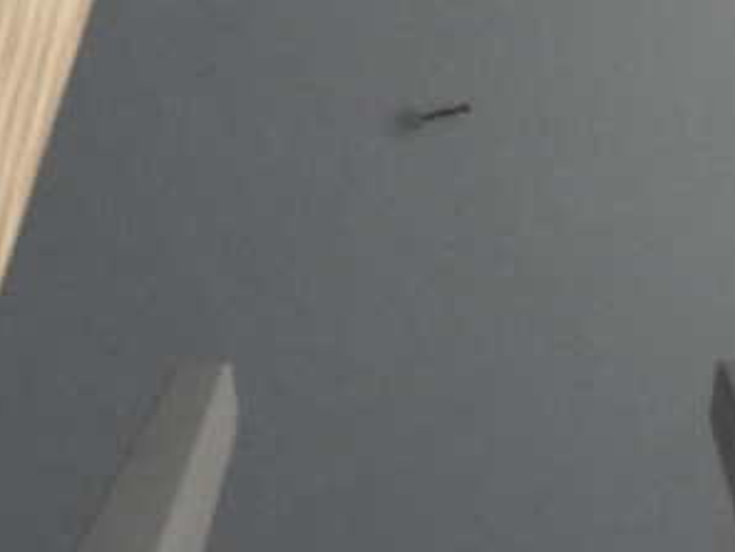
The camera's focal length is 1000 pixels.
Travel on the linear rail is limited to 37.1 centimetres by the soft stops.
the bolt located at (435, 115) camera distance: 37.9 centimetres.
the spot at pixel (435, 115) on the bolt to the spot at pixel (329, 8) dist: 5.7 centimetres.
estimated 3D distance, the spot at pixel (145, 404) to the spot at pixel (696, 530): 22.7 centimetres.
